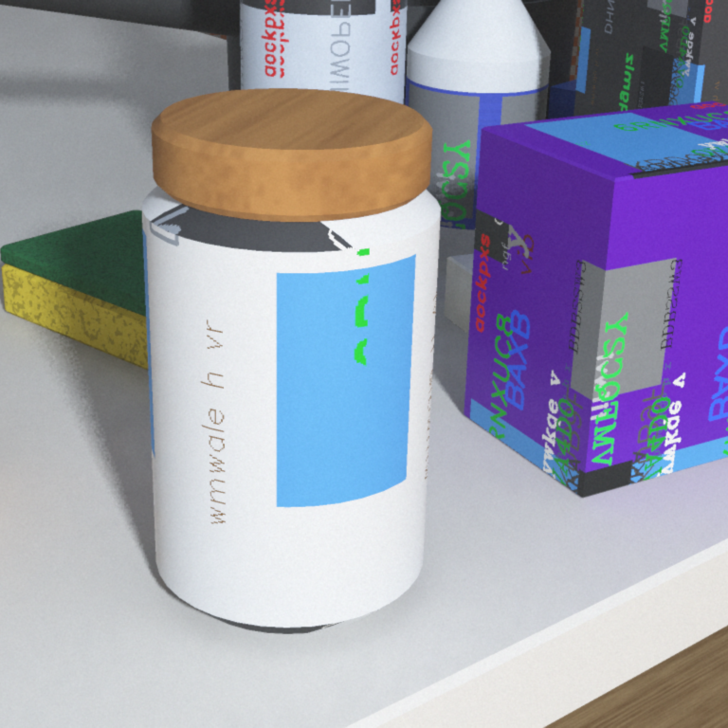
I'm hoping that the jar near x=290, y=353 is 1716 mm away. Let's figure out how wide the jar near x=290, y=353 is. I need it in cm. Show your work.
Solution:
Distance from the camera ≈ 30.8 cm
Edge pixels: (148, 361), (432, 361)
Apparent span = 432 - 148 = 284 px
Focal length ≈ 1370 px
Actual span = distance from the camera * apparent span / focal length = 30.8 * 284 / 1370 = 6.4 cm
